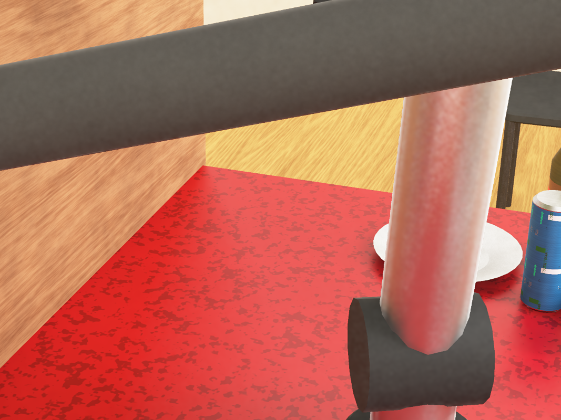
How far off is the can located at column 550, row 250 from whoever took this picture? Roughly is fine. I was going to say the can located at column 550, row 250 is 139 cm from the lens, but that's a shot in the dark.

That's 121 cm.

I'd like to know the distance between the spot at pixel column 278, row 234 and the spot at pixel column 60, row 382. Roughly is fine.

My estimate is 40 cm.

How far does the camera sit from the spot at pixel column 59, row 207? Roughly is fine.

120 cm from the camera.

